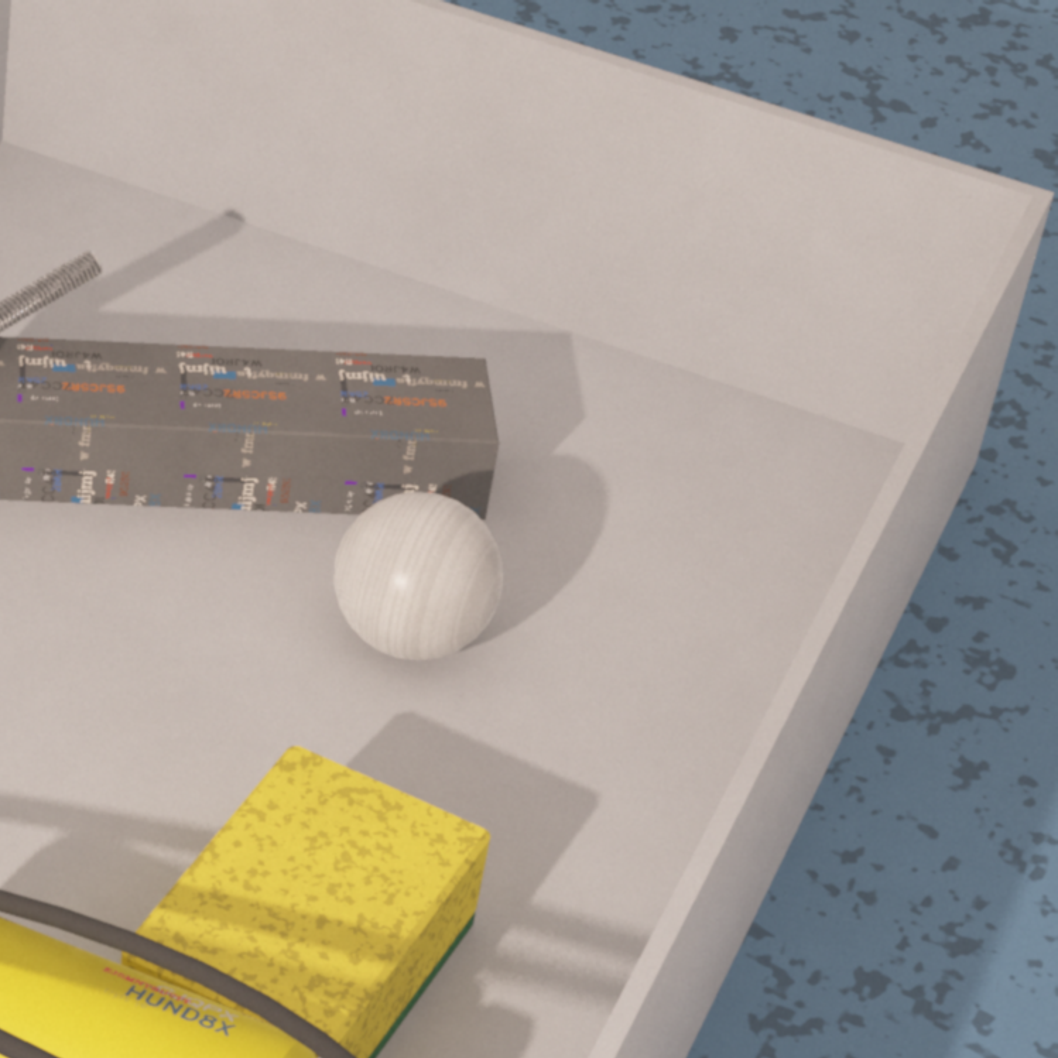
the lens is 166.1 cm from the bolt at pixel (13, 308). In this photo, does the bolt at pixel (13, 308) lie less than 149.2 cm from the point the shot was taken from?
no

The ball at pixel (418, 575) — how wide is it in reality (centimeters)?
about 7 cm

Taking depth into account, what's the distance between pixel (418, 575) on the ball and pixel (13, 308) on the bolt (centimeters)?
about 23.4 cm

